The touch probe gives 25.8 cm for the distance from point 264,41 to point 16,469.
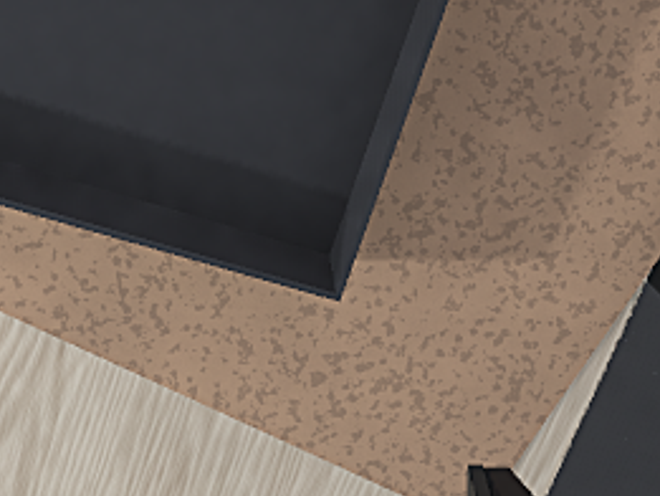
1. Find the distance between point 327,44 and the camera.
41.7 cm
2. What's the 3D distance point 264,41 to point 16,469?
25.8 cm
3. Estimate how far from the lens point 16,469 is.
49.3 cm
